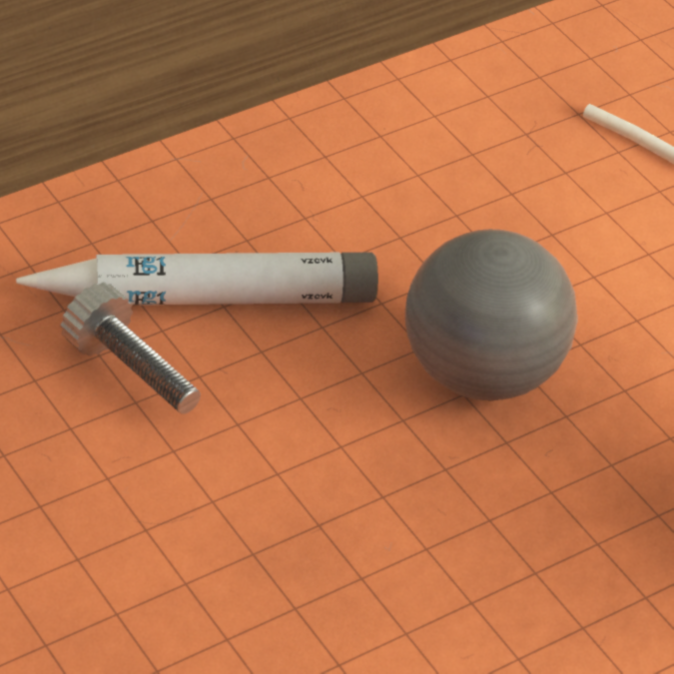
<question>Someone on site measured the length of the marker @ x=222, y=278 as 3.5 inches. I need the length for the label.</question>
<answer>3.5 inches</answer>
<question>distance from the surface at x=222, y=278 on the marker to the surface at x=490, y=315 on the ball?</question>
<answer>Roughly 2.9 inches</answer>
